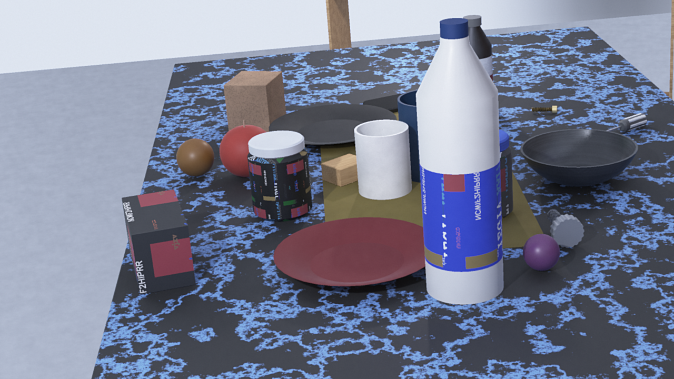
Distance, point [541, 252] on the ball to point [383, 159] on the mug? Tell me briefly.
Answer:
Somewhere around 0.32 m.
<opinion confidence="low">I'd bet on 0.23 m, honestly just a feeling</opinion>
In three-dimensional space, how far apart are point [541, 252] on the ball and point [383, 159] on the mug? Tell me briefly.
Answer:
Somewhere around 0.32 m.
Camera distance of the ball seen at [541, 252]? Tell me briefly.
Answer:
1.35 m, roughly.
